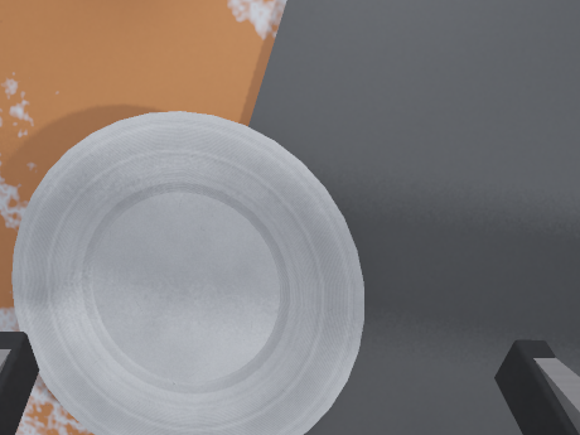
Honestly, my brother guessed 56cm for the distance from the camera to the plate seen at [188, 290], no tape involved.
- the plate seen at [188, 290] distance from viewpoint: 20.6cm
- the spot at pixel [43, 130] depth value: 20.7cm
